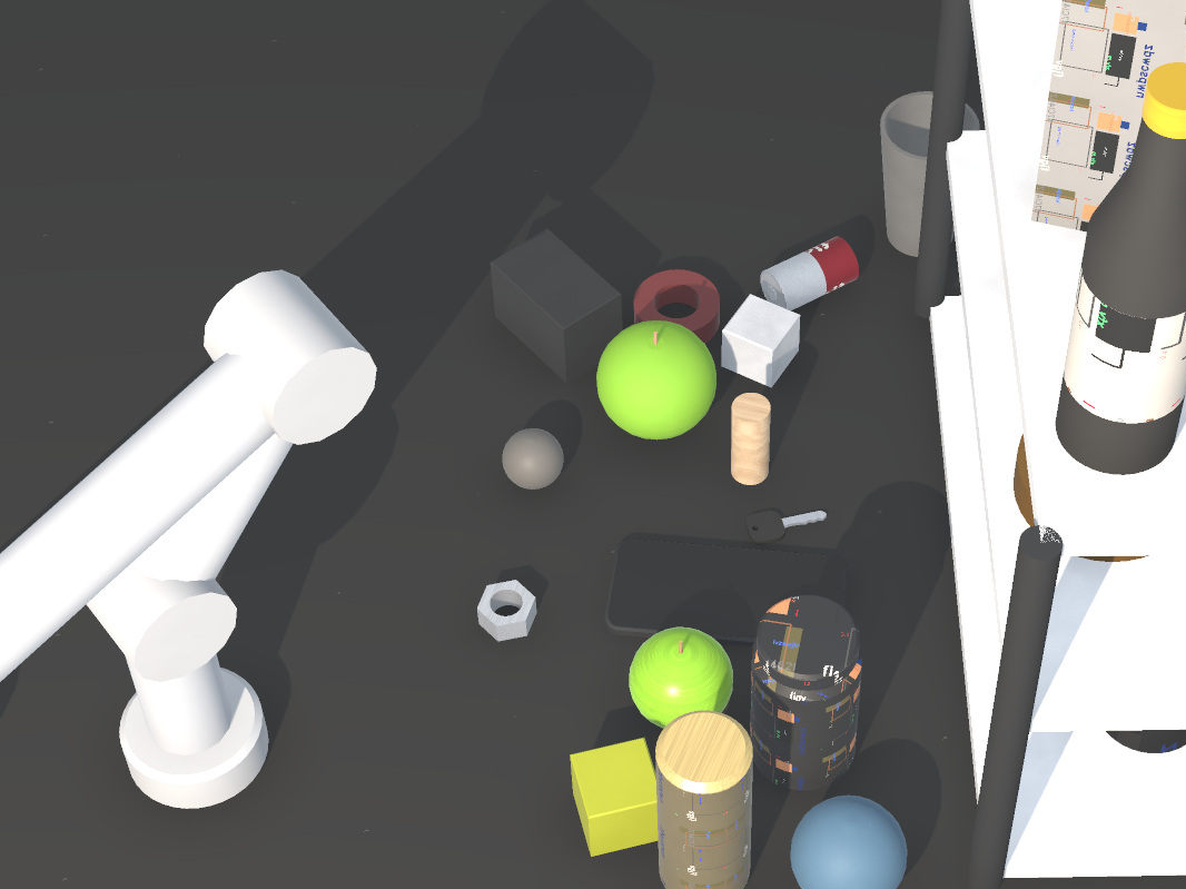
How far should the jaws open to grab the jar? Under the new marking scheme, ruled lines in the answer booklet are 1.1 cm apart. approximately 6.2 cm
